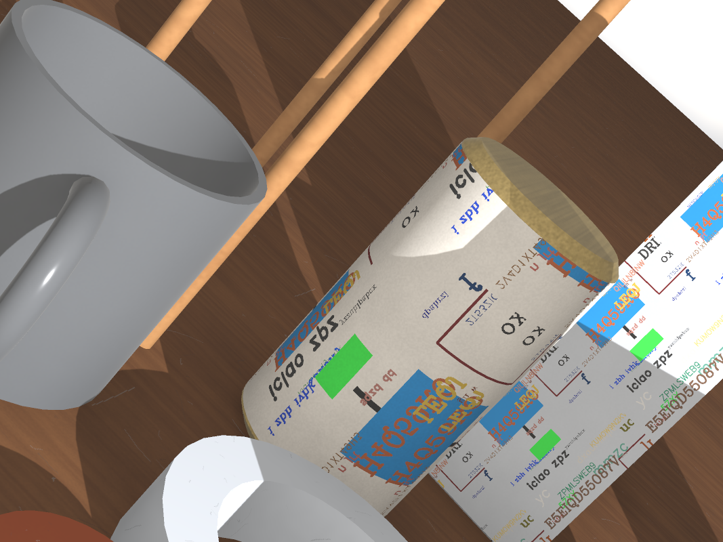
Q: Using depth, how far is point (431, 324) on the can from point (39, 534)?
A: Around 14.6 centimetres.
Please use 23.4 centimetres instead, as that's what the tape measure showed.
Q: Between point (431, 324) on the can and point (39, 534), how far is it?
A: 23.4 centimetres.
